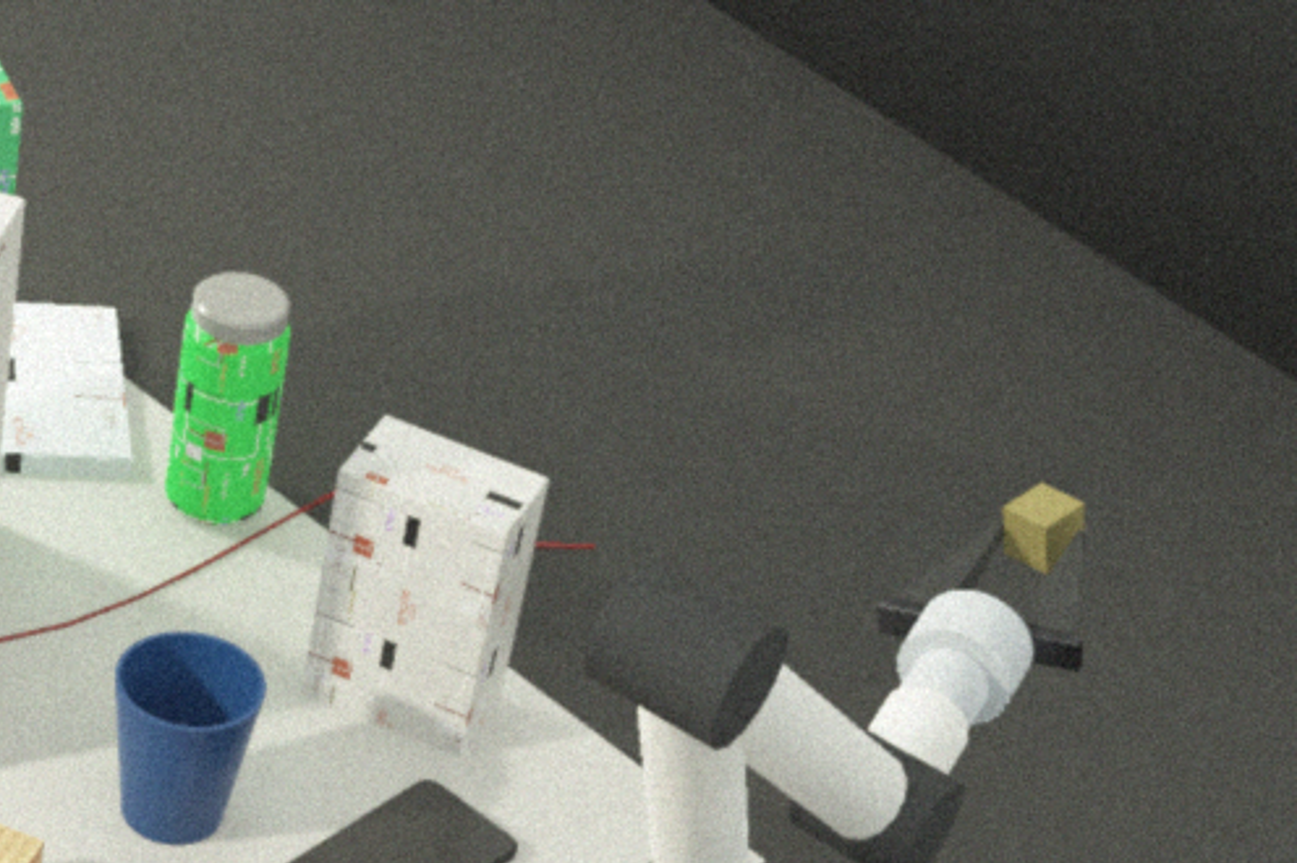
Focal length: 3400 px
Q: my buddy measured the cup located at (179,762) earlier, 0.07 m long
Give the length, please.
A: 0.07 m
